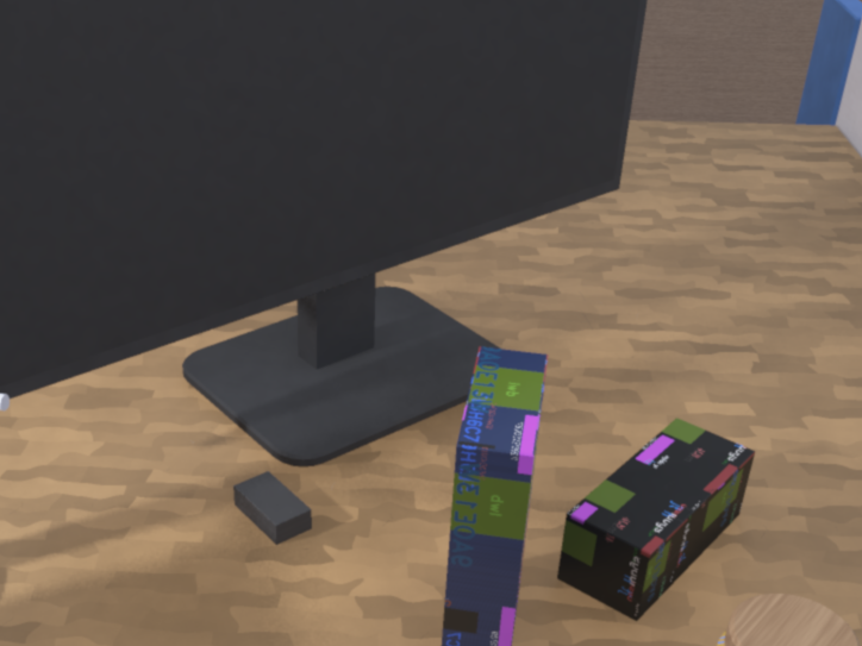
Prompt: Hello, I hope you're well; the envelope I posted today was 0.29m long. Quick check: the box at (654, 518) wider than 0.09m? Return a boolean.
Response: false

